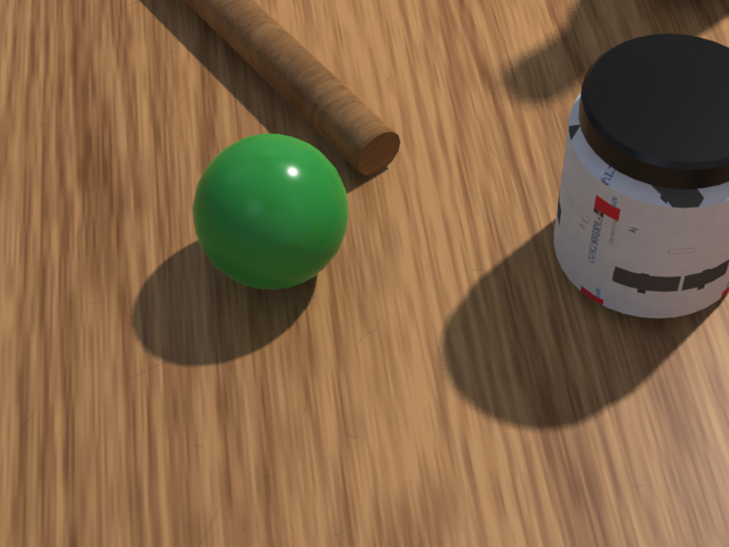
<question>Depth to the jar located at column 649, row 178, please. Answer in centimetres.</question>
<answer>54 cm</answer>
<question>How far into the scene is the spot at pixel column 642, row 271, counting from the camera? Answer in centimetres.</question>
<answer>57.7 cm</answer>
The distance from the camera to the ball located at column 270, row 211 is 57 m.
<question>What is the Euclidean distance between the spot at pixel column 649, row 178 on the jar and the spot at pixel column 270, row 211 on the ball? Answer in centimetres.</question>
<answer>15.1 cm</answer>
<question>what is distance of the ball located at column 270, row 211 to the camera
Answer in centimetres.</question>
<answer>Roughly 57.1 cm. The 57 m figure must have the wrong number or unit.</answer>
